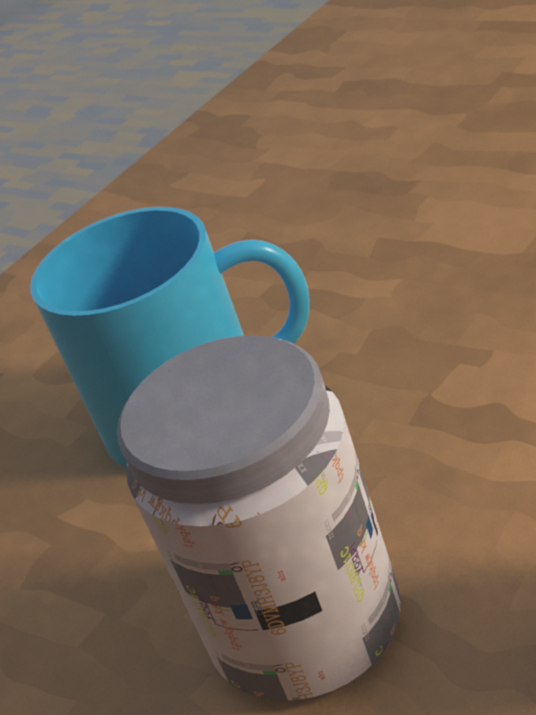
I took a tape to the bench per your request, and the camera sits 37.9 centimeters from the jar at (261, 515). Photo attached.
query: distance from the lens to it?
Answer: 37.9 centimeters
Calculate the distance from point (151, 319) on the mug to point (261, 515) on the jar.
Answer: 15.9 centimeters
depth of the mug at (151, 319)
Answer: 51.4 centimeters
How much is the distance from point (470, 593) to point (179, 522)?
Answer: 13.5 centimeters
